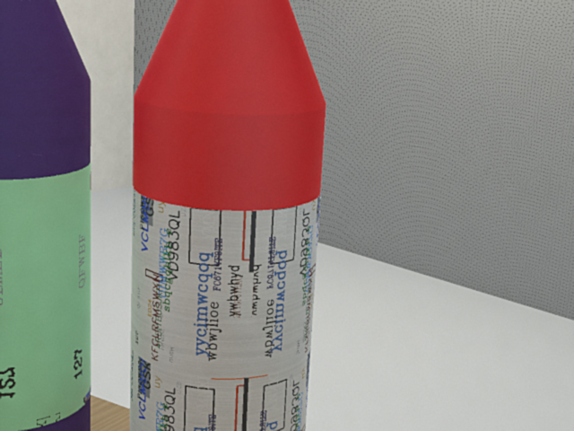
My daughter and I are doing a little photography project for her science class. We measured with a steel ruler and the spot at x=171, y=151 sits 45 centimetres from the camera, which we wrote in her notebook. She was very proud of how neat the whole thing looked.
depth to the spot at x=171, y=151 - 45 centimetres
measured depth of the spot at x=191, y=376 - 47.4 centimetres
